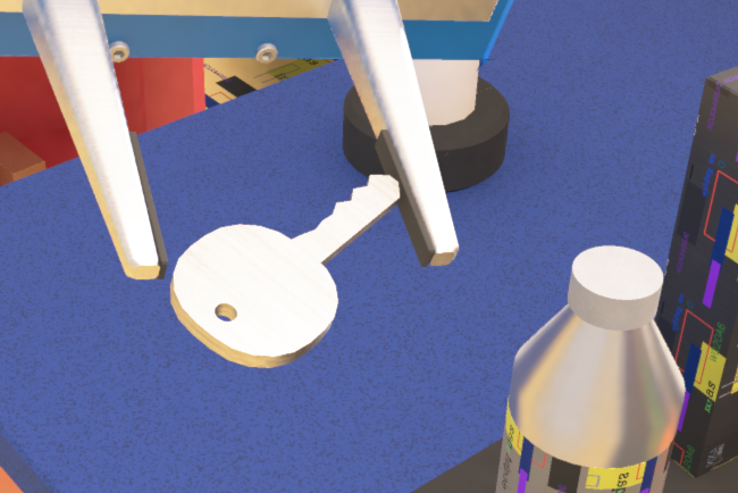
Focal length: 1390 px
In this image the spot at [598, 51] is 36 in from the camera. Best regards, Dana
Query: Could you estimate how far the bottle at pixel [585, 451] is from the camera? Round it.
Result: ~19 in
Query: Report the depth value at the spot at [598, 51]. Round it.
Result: 36 in
